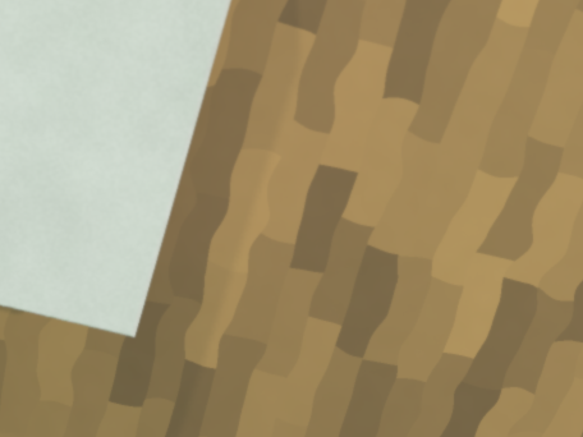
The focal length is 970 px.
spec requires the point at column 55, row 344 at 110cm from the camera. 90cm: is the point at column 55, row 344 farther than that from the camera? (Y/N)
N
